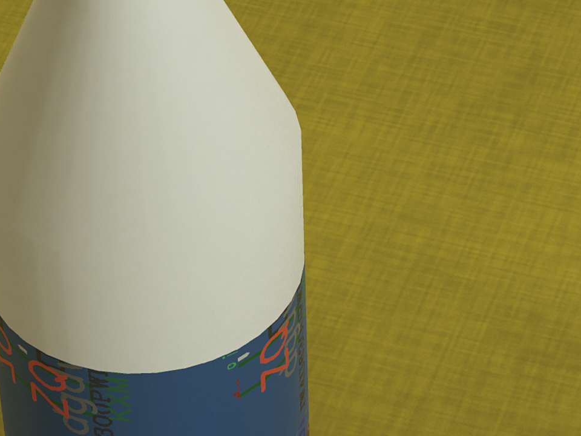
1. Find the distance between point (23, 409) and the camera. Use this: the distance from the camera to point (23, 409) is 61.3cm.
According to the information above, 61.3cm.
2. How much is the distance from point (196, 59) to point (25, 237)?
It comes to 4.9cm.
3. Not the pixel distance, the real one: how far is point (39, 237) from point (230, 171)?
It comes to 3.9cm.
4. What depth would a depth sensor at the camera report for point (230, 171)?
56.9cm.
